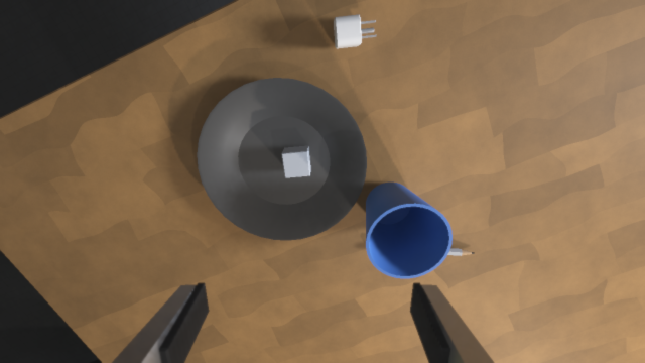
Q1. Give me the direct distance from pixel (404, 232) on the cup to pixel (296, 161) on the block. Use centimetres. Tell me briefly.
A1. About 15.7 centimetres.

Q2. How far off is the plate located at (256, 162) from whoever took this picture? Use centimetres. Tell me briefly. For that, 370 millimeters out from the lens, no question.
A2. That's 37 centimetres.

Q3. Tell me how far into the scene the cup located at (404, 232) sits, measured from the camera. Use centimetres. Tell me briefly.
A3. Depth: 37.8 centimetres.

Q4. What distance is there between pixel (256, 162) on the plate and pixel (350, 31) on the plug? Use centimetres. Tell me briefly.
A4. It comes to 17.7 centimetres.

